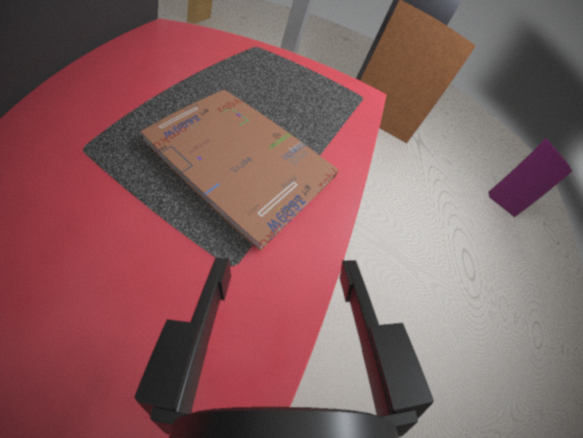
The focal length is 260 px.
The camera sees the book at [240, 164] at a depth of 0.303 m.
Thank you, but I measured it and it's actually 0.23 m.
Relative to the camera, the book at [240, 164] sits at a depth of 0.23 m.
